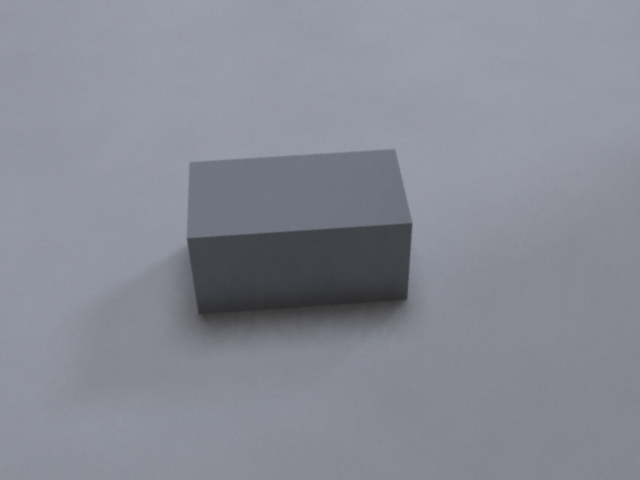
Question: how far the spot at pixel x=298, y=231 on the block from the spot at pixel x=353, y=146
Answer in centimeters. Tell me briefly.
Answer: approx 8.2 centimetres

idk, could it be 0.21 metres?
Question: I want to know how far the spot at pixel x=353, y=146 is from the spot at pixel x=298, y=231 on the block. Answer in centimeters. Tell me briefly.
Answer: I get 8.2 centimetres.

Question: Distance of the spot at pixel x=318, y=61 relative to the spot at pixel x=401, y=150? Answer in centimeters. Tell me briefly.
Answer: About 6.5 centimetres, straight-line.

